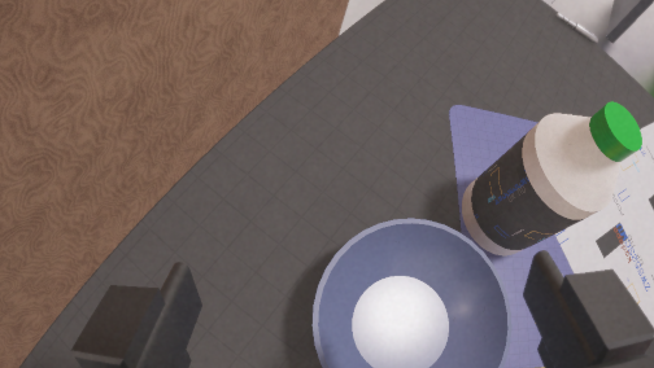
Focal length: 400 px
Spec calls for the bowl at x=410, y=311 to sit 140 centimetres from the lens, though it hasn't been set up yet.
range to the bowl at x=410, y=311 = 24.1 centimetres
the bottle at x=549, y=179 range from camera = 19.2 centimetres
